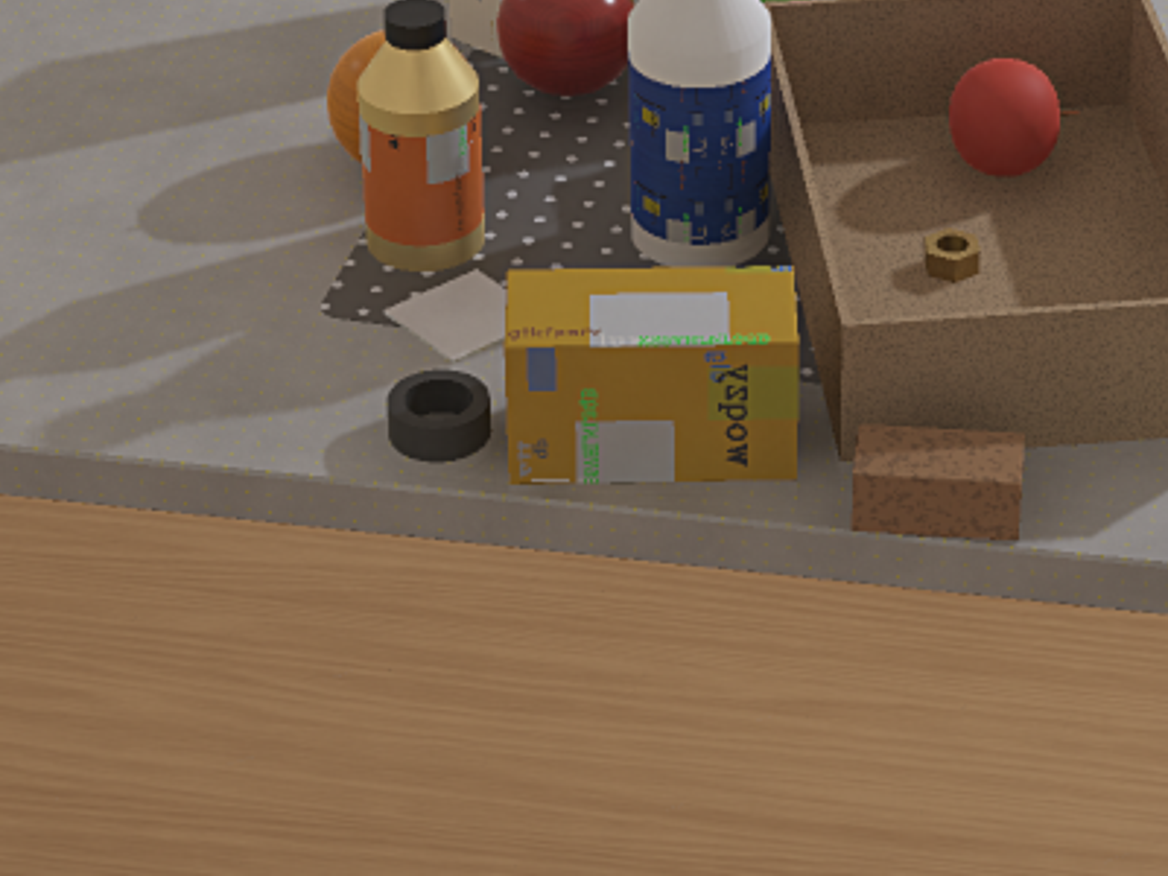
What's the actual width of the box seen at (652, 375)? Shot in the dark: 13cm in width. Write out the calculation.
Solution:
Distance from the camera ~ 177.0 cm
Edges: (506, 377), (795, 373)
Apparent size = sqrt((795 - 506)**2 + (377 - 373)**2) = 289 px
Focal length ~ 3950 px
True size = distance from the camera * apparent size / focal length = 177.0 * 289 / 3950 = 13.0 cm
